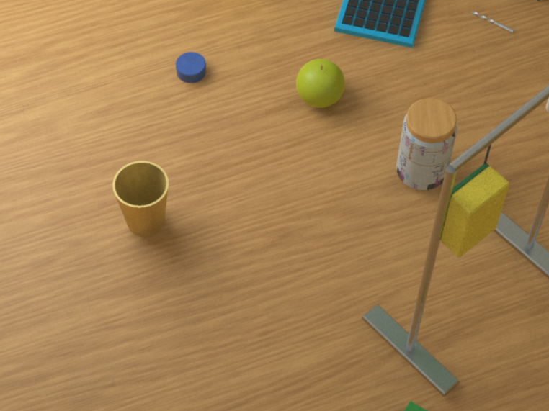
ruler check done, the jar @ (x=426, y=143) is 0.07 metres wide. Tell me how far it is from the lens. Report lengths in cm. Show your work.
True size = 7.0 cm, as given
Edges: (400, 138), (453, 149)
Size in the image = √((453 - 400)² + (149 - 138)²) = 54 px
Focal length ≈ 1270 px
Distance = focal length · true size / size in the image = 1270 · 7.0 / 54 = 164.6 cm
